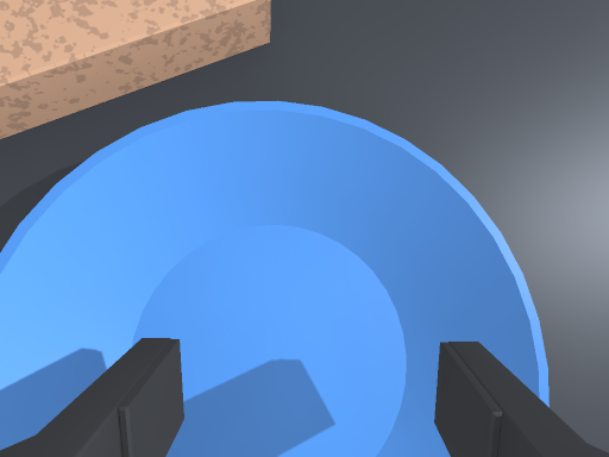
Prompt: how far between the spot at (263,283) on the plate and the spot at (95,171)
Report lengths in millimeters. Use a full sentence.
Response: A straight line from the spot at (263,283) on the plate to the spot at (95,171) would be 59 millimetres long.

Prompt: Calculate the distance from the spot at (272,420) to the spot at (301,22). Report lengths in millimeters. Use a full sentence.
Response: The distance from the spot at (272,420) to the spot at (301,22) is 145 millimetres.

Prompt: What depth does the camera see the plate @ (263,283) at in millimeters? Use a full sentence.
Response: Along the camera's viewing axis, the plate @ (263,283) is 120 millimetres out.

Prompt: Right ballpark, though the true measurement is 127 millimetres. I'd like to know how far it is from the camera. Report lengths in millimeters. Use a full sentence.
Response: The plate @ (263,283) sits 127 millimetres from the camera.

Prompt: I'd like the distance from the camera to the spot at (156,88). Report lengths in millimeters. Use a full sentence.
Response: The camera depth at the spot at (156,88) is 139 millimetres.

